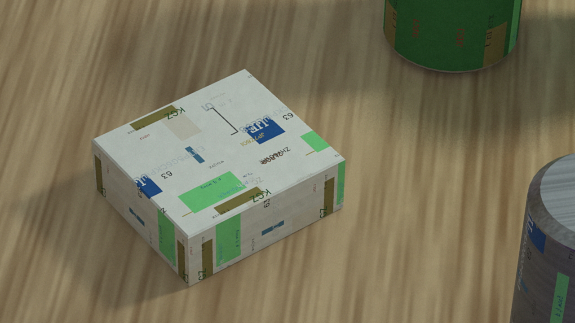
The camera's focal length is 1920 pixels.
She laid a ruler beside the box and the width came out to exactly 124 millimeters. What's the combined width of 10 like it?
1240 millimeters
